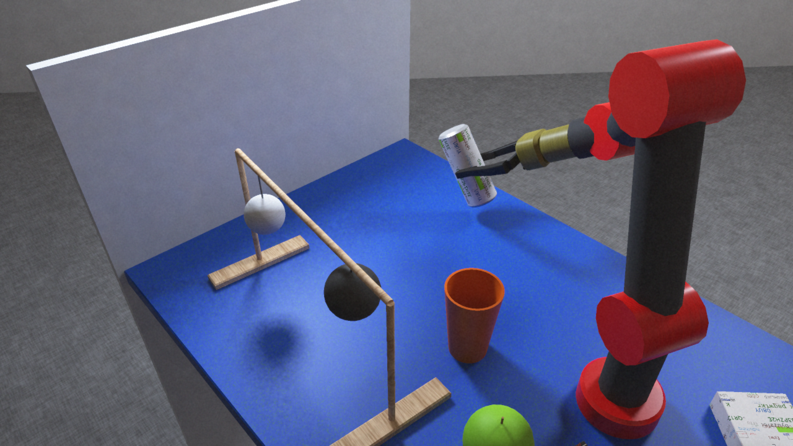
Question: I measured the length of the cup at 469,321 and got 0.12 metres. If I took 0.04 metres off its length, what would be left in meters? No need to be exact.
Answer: 0.08 metres

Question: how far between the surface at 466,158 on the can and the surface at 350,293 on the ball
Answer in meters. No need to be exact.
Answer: 0.41 metres

